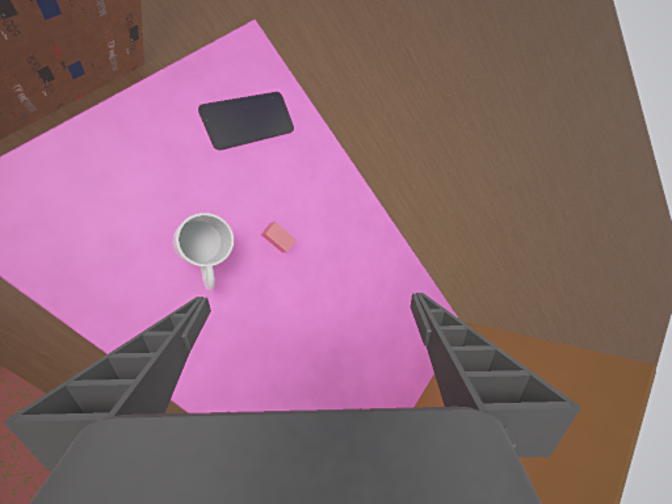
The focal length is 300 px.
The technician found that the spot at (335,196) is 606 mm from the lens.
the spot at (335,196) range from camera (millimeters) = 606
